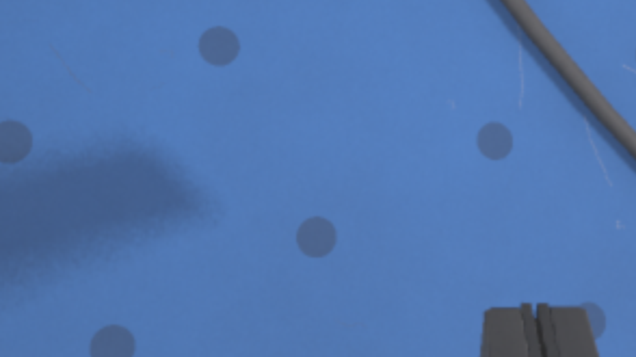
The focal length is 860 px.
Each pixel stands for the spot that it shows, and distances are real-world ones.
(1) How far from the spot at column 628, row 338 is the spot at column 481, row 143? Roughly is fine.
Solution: 6 cm
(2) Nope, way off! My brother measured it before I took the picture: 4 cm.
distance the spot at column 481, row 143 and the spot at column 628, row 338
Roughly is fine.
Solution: 4 cm
